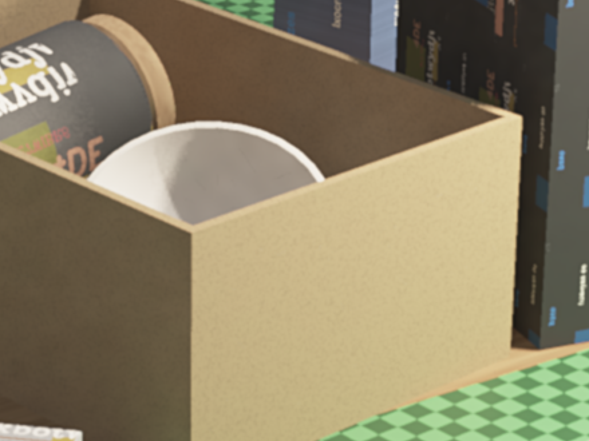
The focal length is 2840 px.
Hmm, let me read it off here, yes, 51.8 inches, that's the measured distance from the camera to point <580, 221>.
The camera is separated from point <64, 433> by 45.6 inches.
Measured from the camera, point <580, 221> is 51.8 inches away.
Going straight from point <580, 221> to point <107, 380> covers 9.5 inches.
